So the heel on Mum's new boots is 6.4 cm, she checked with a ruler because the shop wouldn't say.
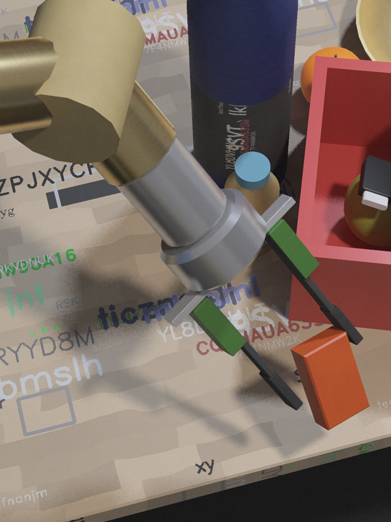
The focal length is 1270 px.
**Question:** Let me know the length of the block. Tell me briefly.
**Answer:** The span of the block along its longest direction is 7 cm.

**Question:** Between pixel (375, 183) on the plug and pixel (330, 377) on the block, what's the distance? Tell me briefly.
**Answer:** Between pixel (375, 183) on the plug and pixel (330, 377) on the block, the distance is 20.3 cm.

